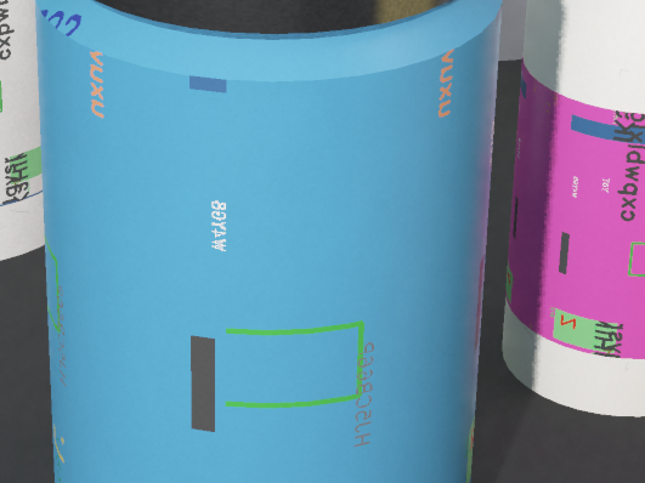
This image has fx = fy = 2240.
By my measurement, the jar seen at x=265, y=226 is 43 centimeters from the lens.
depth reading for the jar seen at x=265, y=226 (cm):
43
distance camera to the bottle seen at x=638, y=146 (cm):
52.9
